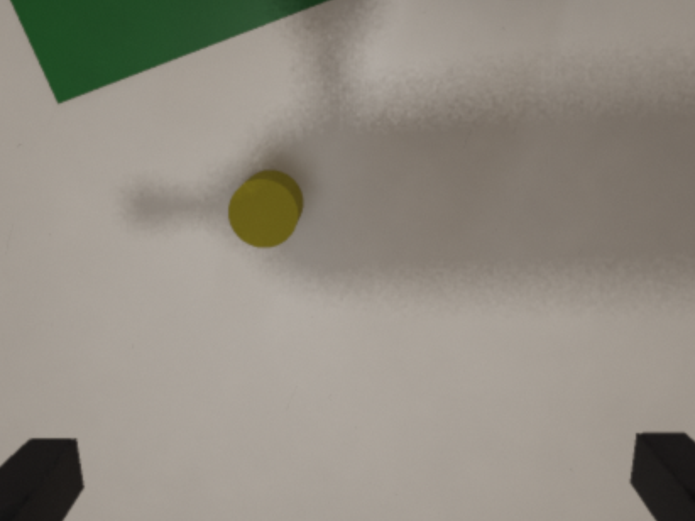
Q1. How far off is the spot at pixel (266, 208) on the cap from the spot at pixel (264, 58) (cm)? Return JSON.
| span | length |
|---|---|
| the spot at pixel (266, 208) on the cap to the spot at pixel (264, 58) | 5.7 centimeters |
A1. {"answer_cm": 5.7}

